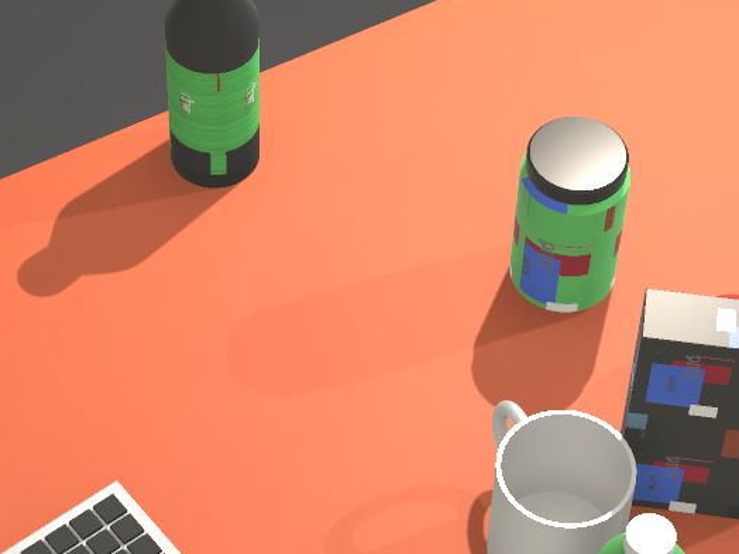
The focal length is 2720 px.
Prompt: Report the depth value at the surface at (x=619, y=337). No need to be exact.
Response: Looks like 6 ft.

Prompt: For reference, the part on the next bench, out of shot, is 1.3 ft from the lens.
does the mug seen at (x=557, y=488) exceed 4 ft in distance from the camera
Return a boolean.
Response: true

